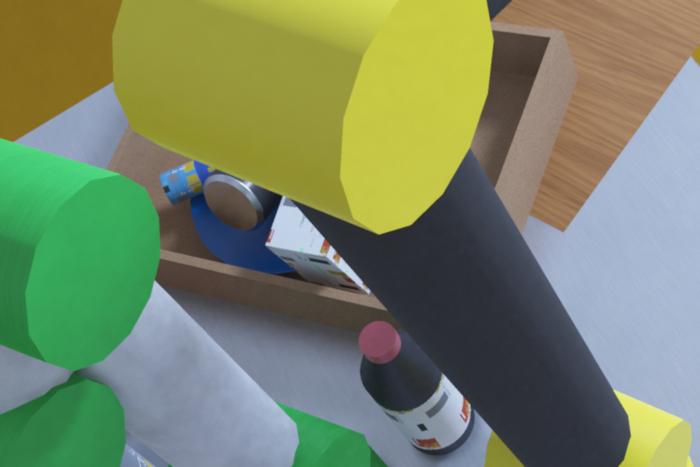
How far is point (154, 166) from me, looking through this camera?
roughly 144.5 cm
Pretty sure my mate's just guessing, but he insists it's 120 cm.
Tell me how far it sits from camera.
roughly 144.5 cm
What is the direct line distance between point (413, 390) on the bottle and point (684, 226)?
roughly 30.5 cm
